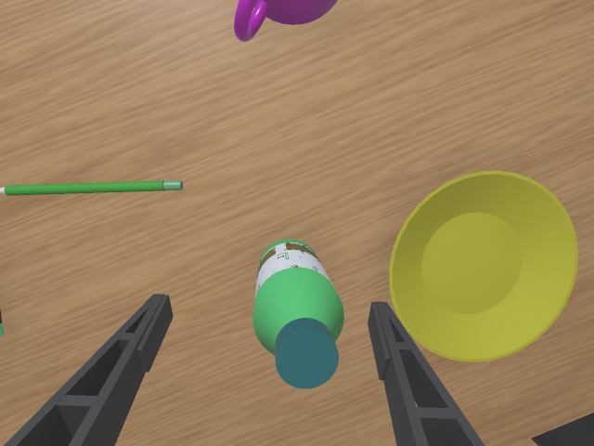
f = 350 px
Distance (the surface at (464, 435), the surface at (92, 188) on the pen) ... 29cm.
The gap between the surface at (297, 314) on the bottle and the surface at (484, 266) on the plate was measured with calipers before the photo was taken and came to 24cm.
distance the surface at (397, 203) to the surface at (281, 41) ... 18cm.
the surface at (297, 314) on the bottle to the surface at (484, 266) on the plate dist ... 24cm.
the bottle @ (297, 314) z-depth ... 19cm.
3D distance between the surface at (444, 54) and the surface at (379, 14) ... 7cm.
